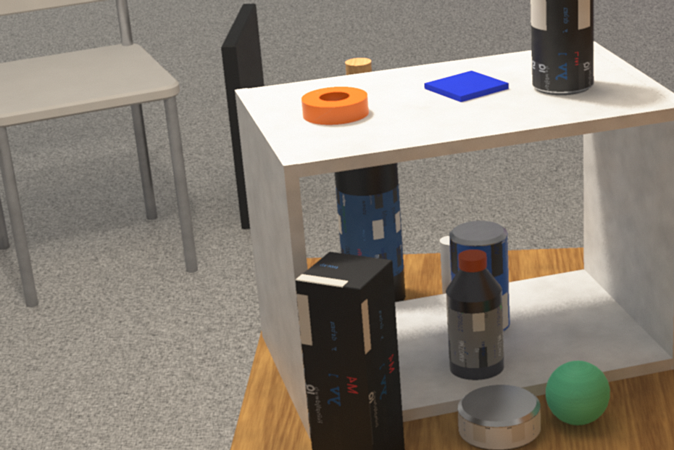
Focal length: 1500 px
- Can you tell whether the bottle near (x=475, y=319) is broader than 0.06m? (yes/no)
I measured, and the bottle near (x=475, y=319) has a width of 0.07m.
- yes
